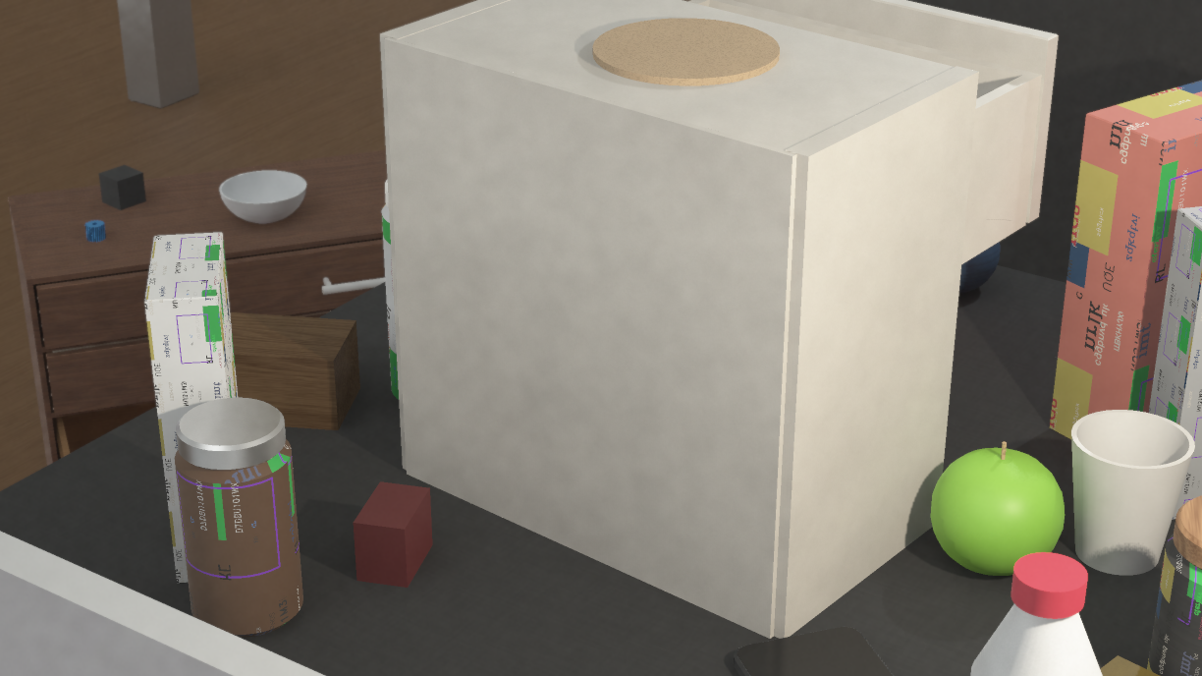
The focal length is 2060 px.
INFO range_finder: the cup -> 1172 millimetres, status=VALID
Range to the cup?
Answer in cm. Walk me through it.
Distance = 117.2 cm (as stated)
So the depth is 117.2 cm.
